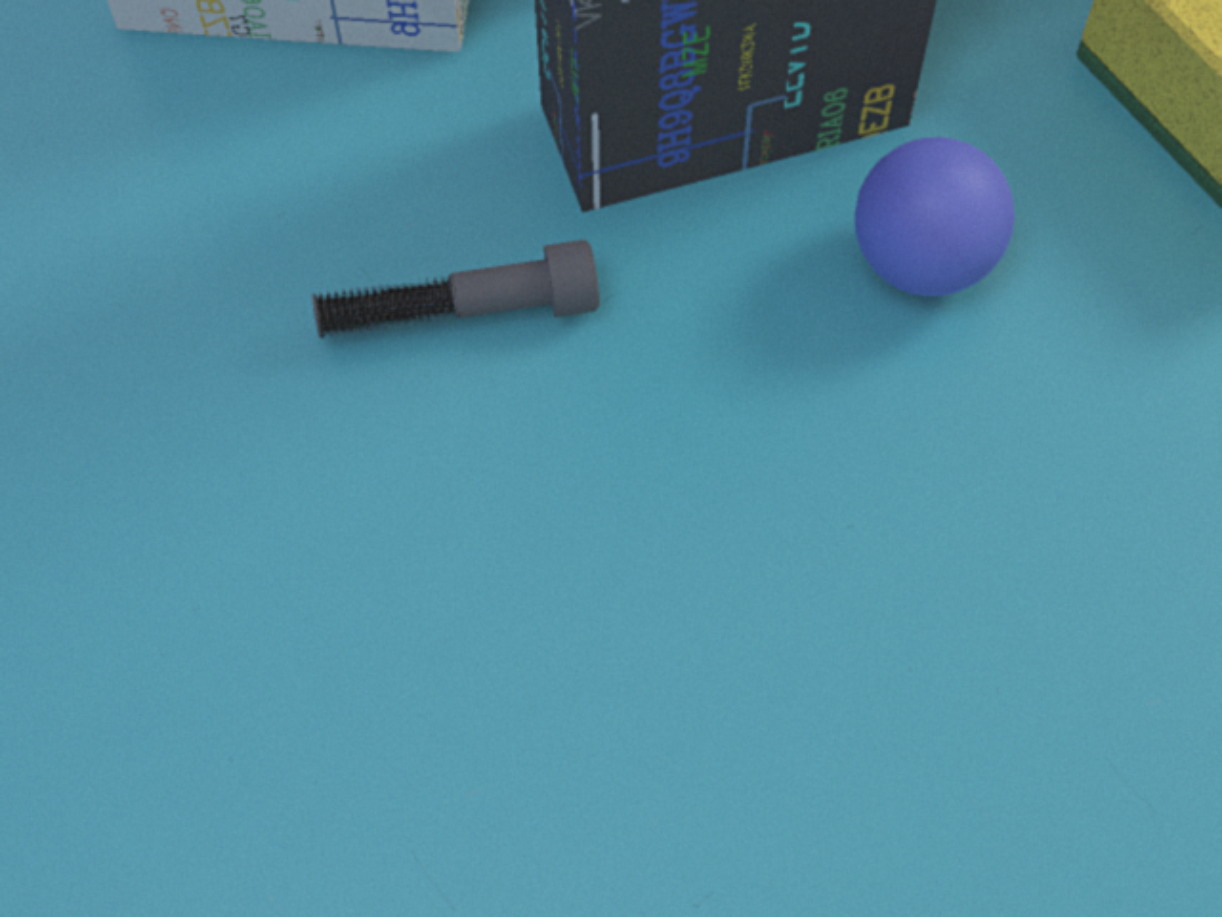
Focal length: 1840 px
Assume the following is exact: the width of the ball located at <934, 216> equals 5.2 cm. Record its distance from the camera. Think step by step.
Actual size ≈ 5.2 cm (given)
Opposite edges: (854, 216), (1012, 216)
Size in the image = 1012 - 854 = 158 px
Depth = focal length * actual size / size in the image = 1840 * 5.2 / 158 = 60.6 cm
